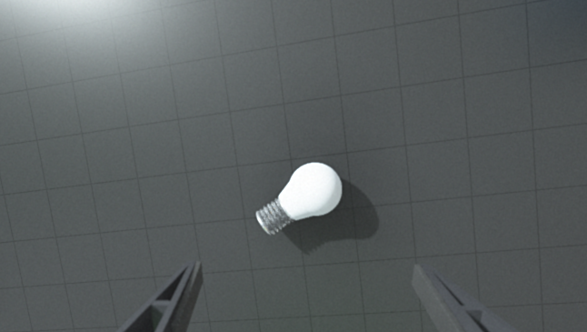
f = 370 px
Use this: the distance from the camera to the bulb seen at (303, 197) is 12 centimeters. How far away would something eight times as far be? 96 centimeters
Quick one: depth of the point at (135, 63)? roughly 14 centimeters
